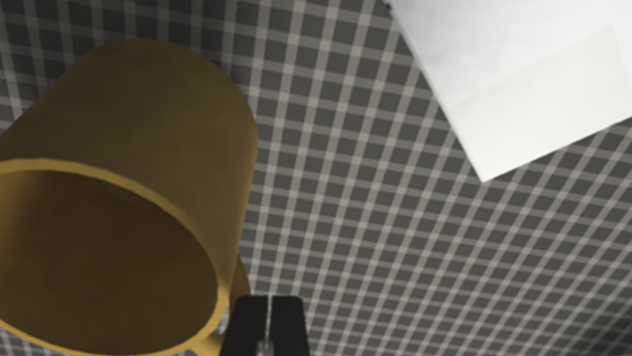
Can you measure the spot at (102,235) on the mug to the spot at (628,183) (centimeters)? Approx. 22.1 cm.
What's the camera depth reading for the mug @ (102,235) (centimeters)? Approx. 19.2 cm.
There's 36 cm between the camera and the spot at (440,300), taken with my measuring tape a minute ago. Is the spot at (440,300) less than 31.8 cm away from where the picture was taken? No.
